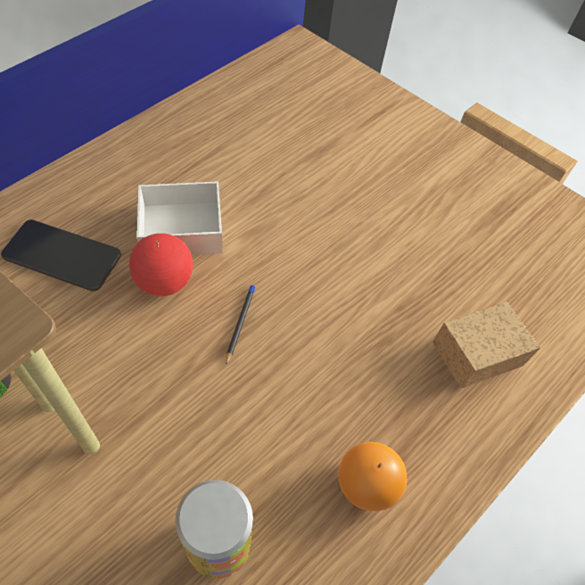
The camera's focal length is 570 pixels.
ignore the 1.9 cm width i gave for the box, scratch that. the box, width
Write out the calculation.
Depth ≈ 67.9 cm
Edges: (443, 359), (526, 328)
Size in the image = sqrt((526 - 443)^2 + (359 - 328)^2) = 89 px
Actual size = depth * size in the image / focal length = 67.9 * 89 / 570 = 10.6 cm
